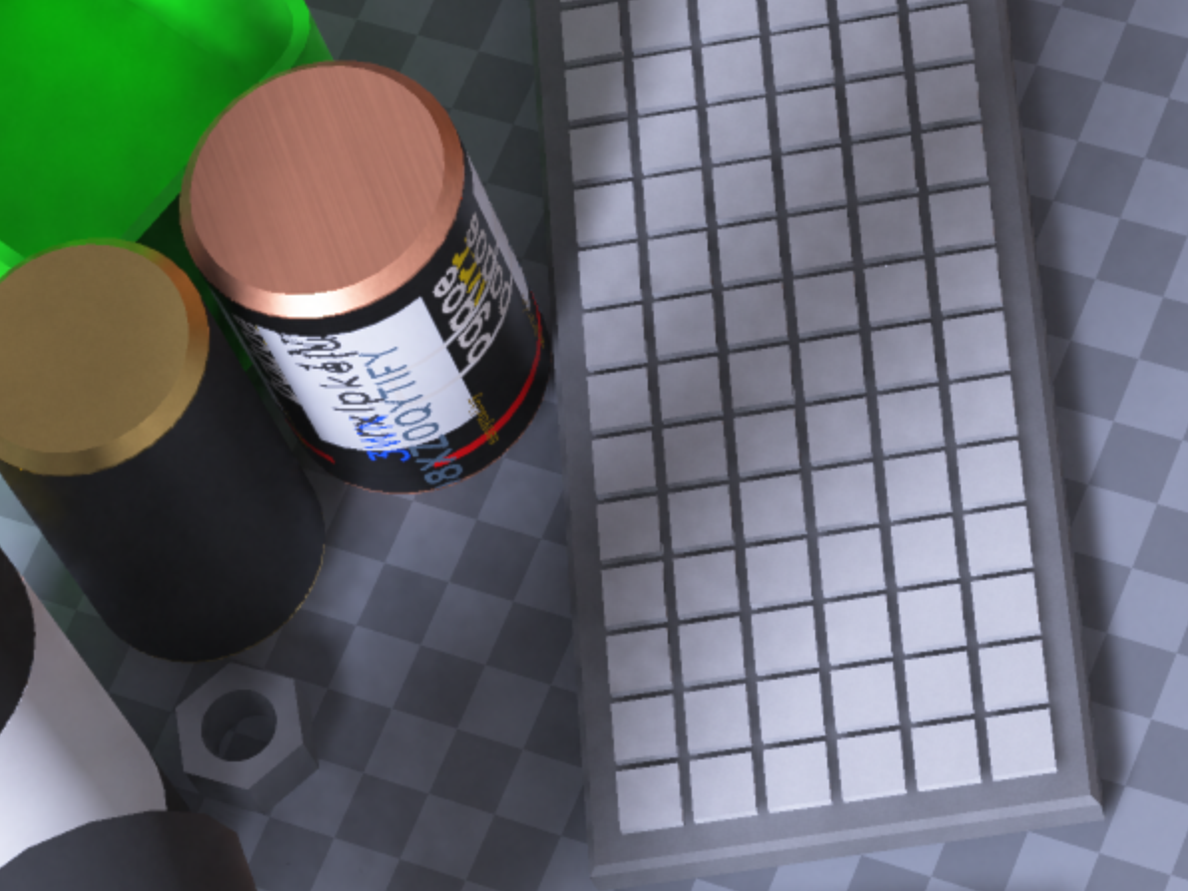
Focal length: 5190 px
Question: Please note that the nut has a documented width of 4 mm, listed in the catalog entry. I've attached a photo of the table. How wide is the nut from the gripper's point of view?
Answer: That 4 mm doesn't fit this picture. I'd estimate 4 cm.

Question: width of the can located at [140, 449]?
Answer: 6 cm

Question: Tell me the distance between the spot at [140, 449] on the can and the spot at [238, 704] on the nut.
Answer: 11 cm

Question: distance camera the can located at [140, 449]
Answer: 127 cm

